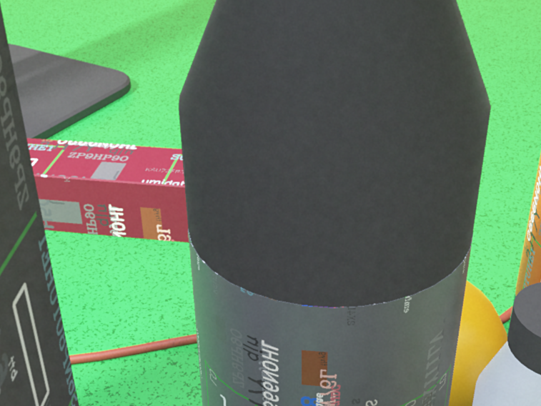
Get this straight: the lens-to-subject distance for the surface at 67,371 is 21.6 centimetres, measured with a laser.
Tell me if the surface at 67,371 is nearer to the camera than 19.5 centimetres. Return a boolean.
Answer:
False
